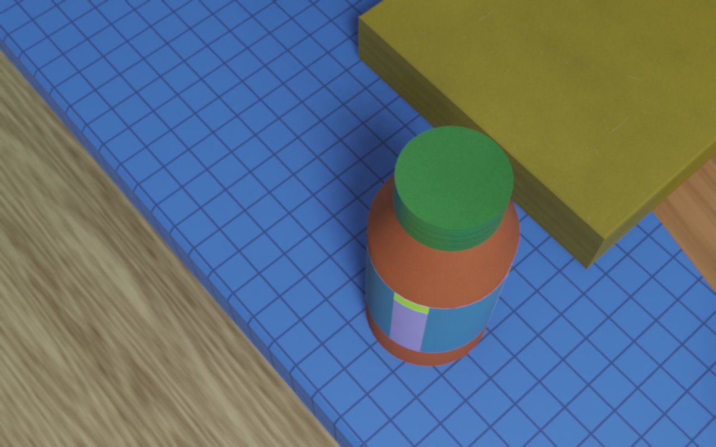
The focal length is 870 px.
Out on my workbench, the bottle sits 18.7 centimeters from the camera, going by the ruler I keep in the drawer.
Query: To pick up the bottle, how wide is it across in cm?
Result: 3.5 centimeters
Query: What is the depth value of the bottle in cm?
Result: From what you told me, 18.7 centimeters.
